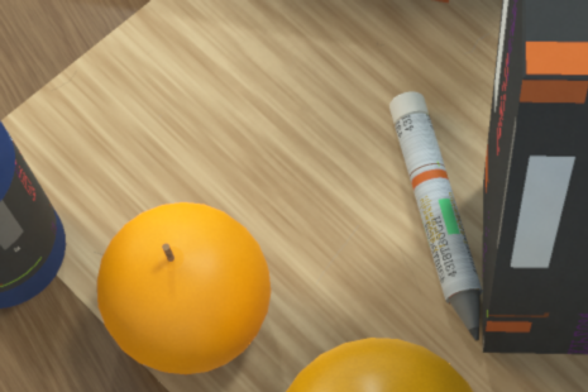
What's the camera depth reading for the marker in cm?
Approximately 50.7 cm
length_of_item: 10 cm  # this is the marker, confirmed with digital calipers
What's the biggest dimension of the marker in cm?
10 cm
